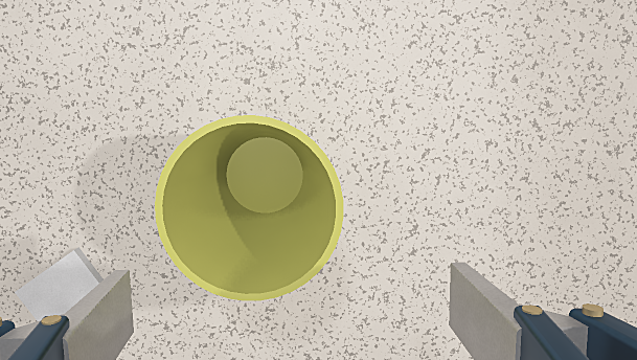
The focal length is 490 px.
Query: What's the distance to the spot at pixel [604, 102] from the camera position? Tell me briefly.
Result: The camera is 11.7 inches from the spot at pixel [604, 102].
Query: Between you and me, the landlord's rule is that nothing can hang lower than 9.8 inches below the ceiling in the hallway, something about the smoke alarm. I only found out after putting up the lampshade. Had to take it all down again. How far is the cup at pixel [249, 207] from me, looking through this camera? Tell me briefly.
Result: The cup at pixel [249, 207] sits about 11.5 inches away.
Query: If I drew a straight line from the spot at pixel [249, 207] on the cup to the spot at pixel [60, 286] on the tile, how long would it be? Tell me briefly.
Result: 5 inches
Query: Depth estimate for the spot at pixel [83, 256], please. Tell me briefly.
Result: Roughly 11.5 inches.
